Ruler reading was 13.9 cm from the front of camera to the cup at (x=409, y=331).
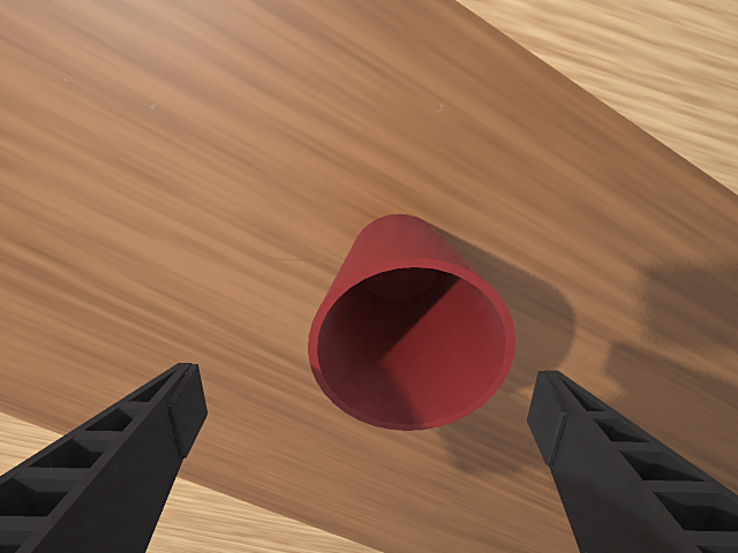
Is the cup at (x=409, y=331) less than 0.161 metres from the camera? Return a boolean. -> true
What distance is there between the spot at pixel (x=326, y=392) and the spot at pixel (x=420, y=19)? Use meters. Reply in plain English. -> I get 0.106 metres.
